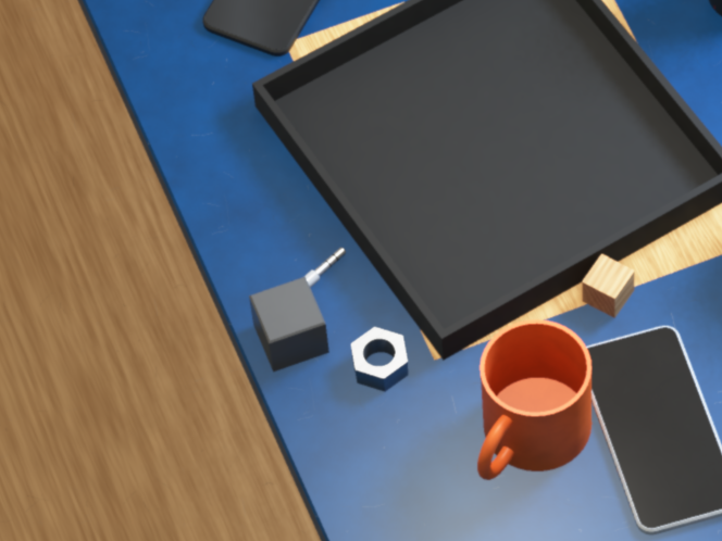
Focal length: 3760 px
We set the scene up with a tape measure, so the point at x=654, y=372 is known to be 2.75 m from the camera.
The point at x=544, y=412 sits 2.65 m from the camera.
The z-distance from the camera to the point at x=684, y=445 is 2.72 m.
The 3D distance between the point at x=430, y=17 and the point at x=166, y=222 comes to 0.91 m.
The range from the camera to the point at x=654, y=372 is 2.75 m.
